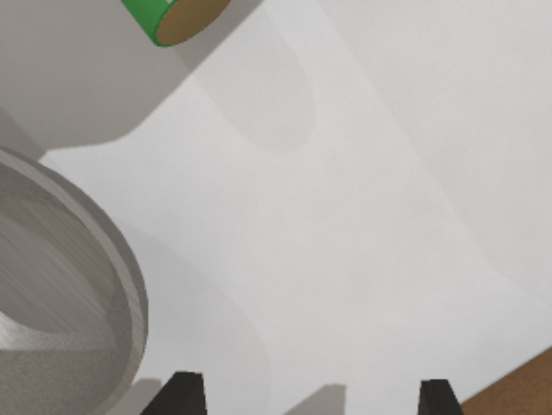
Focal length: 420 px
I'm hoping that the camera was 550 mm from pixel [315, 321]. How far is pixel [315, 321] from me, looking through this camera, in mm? 144 mm
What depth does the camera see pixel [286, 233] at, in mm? 139 mm
